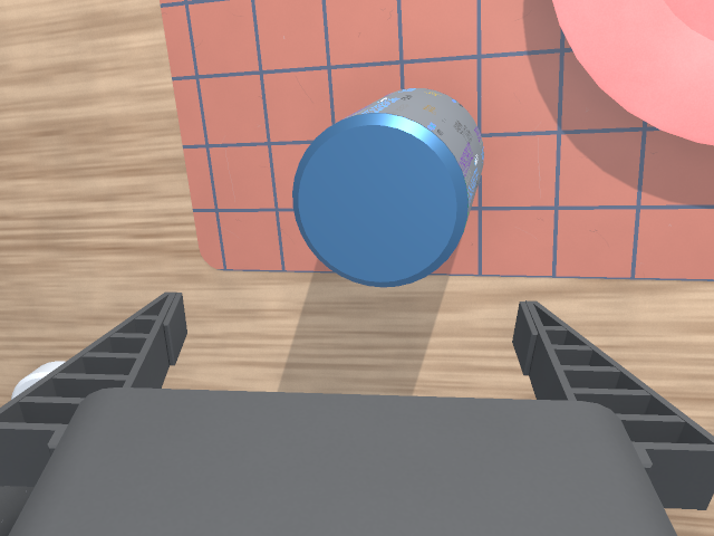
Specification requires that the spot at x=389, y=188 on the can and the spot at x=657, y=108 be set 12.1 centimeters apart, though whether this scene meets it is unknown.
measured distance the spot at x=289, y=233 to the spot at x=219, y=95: 9.2 centimeters.
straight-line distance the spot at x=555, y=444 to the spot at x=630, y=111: 25.2 centimeters.
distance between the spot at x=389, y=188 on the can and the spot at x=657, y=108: 14.8 centimeters.
